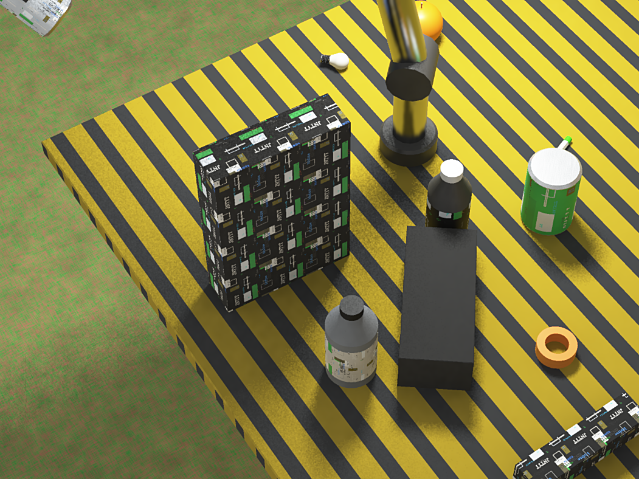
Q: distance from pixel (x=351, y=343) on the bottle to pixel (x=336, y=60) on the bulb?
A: 0.57 m
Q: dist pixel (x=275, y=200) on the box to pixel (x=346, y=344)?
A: 0.2 m
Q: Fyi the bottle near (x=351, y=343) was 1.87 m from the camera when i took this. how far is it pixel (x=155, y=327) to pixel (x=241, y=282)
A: 1.06 m
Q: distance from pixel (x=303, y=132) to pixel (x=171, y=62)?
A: 1.7 m
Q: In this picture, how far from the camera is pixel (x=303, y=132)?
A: 1.85 m
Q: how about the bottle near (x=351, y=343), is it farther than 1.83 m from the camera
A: yes
